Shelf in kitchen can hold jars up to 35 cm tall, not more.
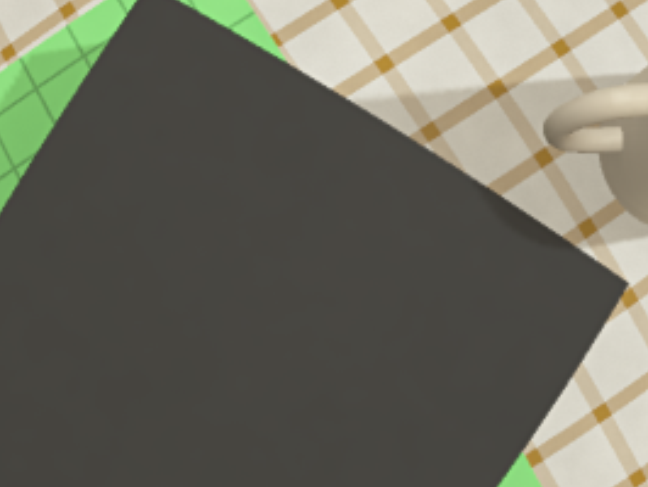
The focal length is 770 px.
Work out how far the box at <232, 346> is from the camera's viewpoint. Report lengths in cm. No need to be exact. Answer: 26 cm.
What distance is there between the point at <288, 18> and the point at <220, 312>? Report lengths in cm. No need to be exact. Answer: 14 cm.
